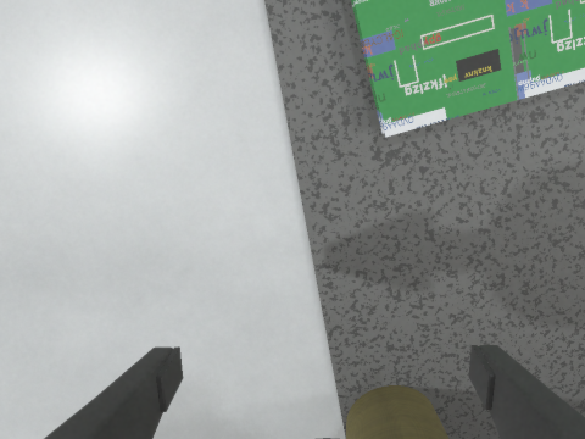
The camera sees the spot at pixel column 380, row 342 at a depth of 23.3cm.
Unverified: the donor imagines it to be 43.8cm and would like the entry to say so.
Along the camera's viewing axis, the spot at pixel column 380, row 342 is 23.3cm out.
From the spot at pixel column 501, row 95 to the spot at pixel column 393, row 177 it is 5.7cm.
